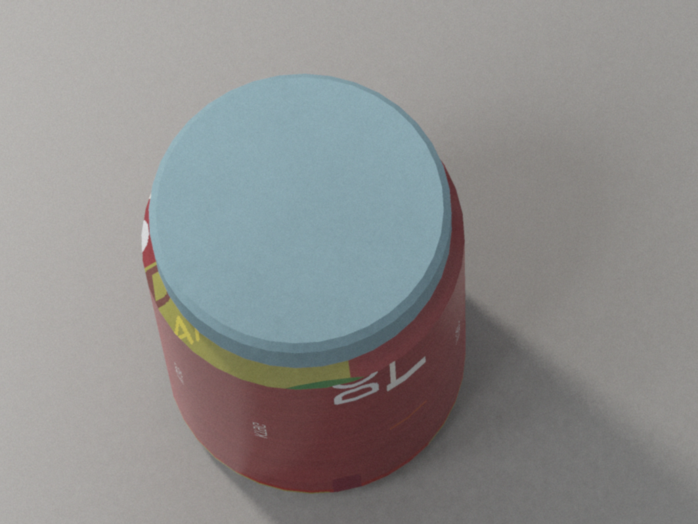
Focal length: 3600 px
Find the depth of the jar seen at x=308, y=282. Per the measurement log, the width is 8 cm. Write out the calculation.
Actual span = 8.0 cm (given)
Edge pixels: (155, 318), (464, 248)
Apparent span = √((464 − 155)² + (318 − 248)²) = 317 px
Depth = focal length × actual span ÷ apparent span = 3600 × 8.0 ÷ 317 = 90.9 cm
